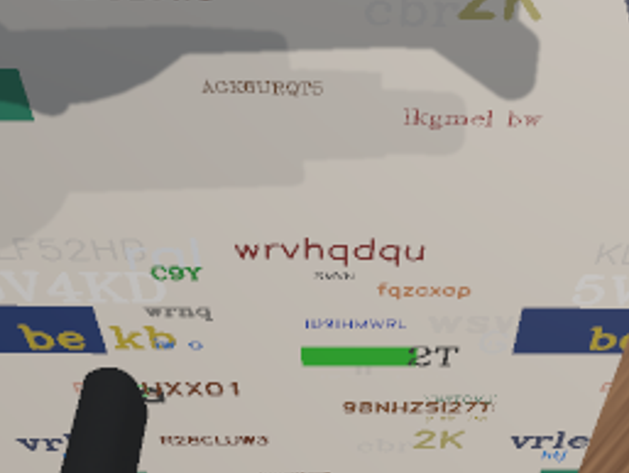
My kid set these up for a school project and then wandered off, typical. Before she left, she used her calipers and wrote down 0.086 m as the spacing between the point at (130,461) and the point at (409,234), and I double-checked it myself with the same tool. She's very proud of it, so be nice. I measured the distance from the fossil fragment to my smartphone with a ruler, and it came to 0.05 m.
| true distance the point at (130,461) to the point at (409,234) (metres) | 0.086 |
